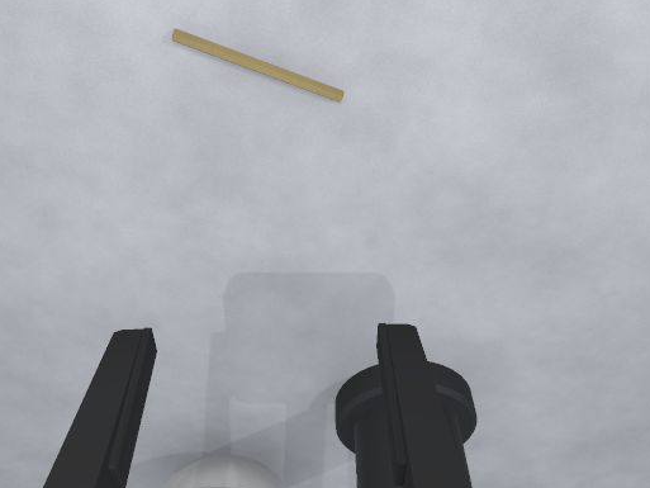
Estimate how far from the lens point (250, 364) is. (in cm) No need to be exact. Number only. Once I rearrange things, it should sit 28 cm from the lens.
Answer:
39
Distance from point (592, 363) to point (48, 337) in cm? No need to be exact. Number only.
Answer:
33
